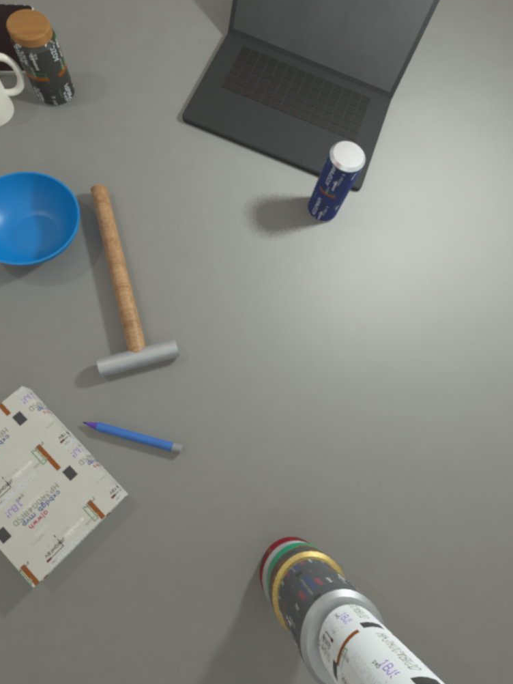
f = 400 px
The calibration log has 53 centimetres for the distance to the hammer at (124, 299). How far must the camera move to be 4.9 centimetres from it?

48.1 centimetres

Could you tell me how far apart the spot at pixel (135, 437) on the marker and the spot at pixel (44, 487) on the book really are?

about 11.1 centimetres

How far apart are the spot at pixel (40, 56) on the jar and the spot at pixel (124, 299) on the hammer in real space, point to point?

about 35.8 centimetres

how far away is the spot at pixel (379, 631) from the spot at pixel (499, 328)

about 51.3 centimetres

